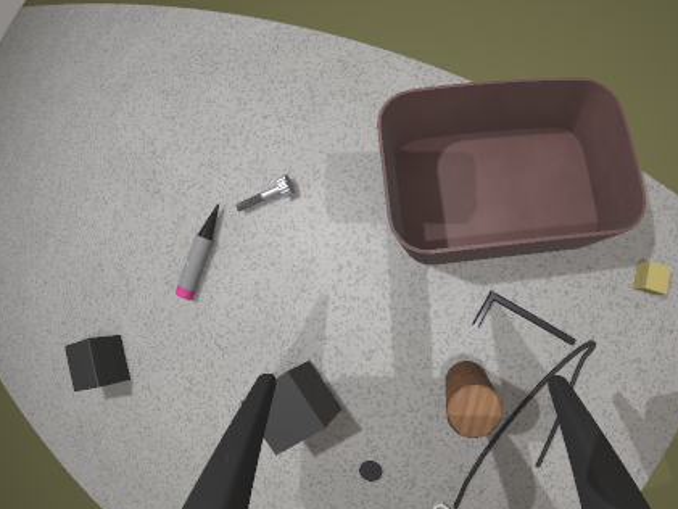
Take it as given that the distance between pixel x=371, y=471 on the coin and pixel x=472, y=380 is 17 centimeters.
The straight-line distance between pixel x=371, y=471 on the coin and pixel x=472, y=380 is 17 centimeters.
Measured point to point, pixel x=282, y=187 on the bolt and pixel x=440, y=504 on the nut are 35.3 centimeters apart.
